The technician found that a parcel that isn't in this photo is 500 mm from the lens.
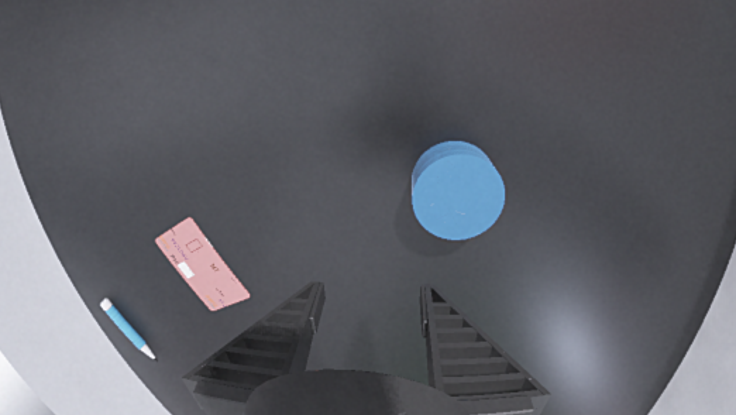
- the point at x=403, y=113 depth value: 207 mm
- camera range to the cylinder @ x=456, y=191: 197 mm
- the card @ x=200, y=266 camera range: 277 mm
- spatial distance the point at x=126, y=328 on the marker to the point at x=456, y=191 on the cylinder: 387 mm
